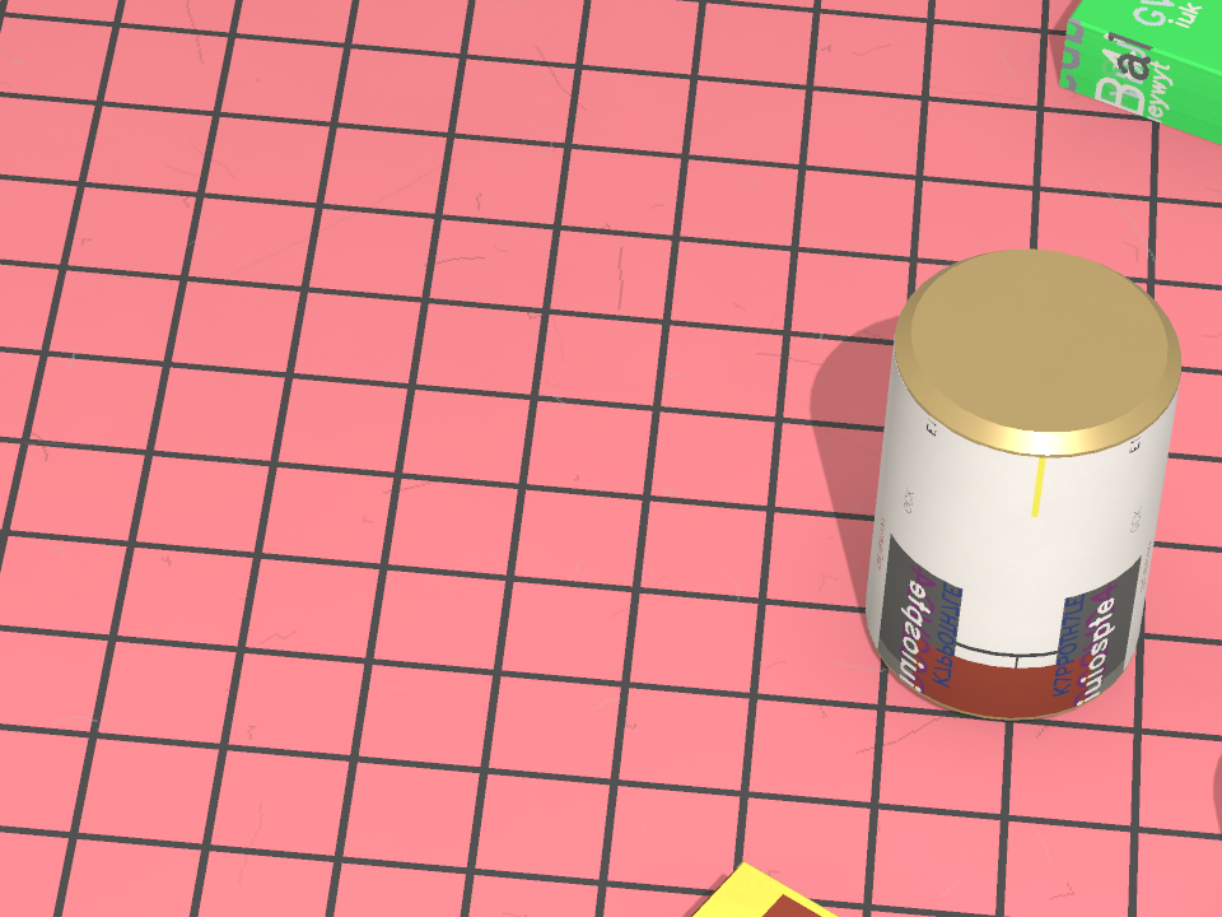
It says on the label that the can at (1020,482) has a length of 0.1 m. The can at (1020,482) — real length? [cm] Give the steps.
Physical span ≈ 10.0 cm (given)
Answer: 10.0 cm
